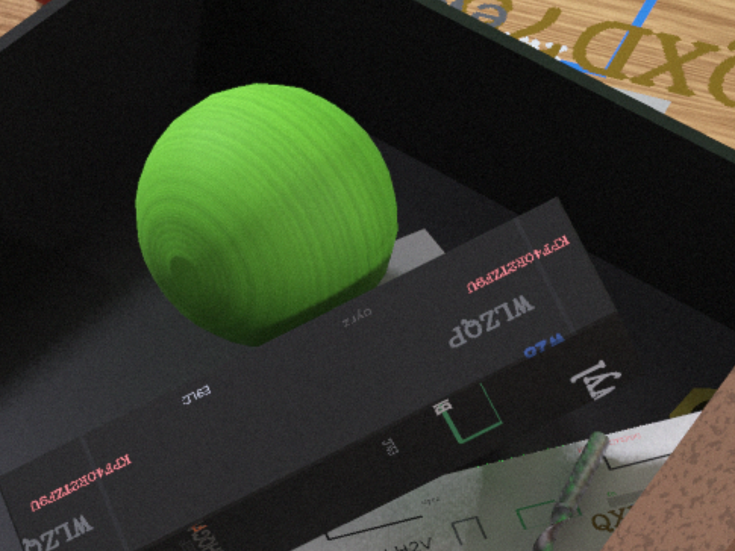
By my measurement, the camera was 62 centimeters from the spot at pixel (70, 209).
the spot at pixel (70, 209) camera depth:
62 centimeters
